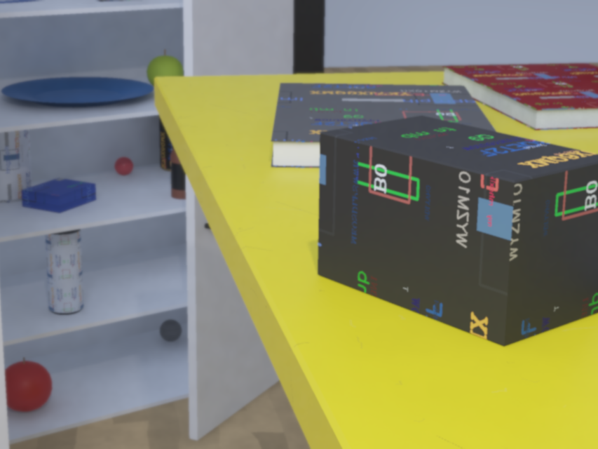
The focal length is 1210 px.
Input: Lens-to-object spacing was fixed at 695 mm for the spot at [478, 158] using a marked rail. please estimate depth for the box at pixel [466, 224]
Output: 677 mm
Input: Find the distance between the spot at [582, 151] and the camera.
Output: 714 mm
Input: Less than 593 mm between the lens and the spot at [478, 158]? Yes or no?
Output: no
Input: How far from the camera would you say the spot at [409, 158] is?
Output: 703 mm
